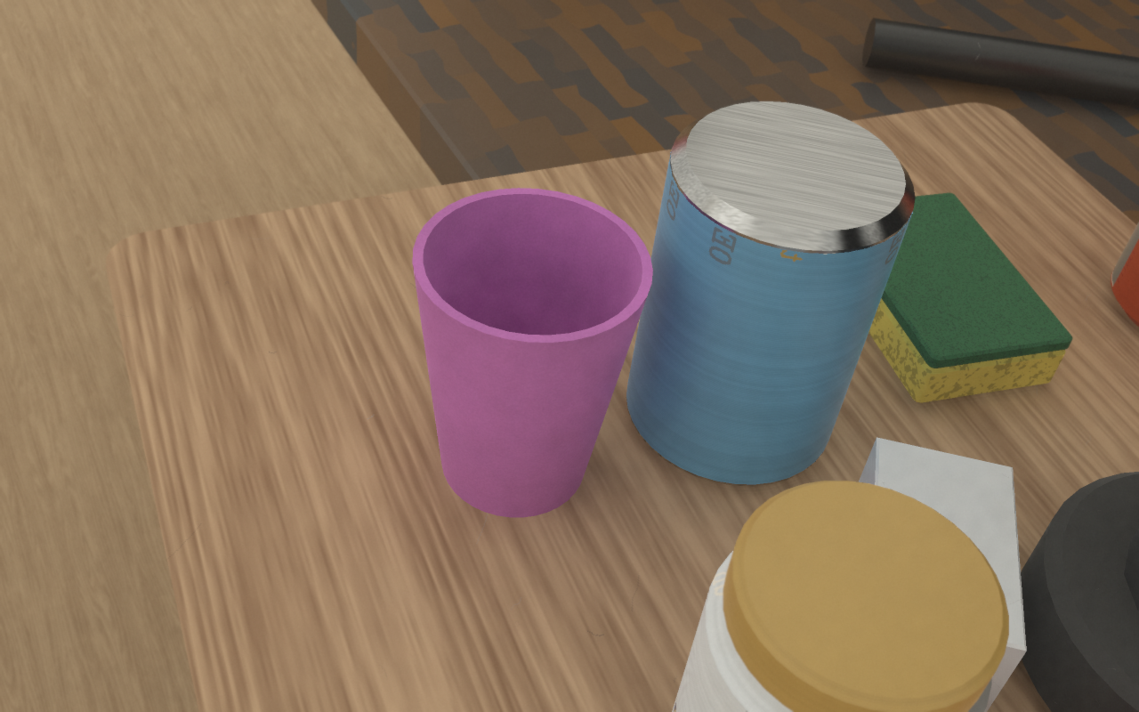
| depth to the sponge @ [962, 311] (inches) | 17.8 |
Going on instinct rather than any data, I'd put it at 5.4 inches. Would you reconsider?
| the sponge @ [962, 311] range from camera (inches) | 17.8 |
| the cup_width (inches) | 2.4 |
